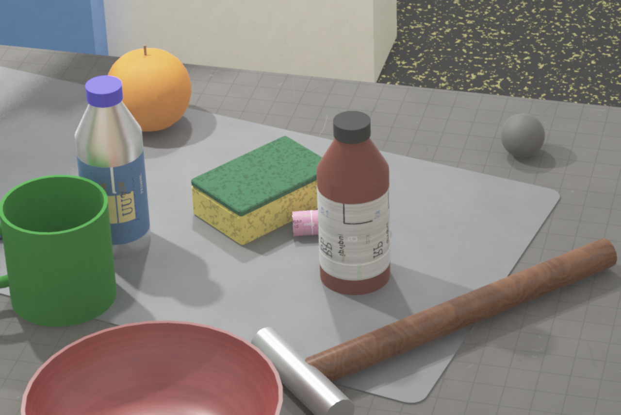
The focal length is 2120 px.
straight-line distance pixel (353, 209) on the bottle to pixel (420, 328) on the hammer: 0.11 m
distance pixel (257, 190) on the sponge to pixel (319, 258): 0.1 m
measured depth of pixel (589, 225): 1.83 m
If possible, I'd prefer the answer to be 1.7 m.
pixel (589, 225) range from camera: 1.83 m
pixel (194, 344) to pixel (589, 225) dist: 0.39 m
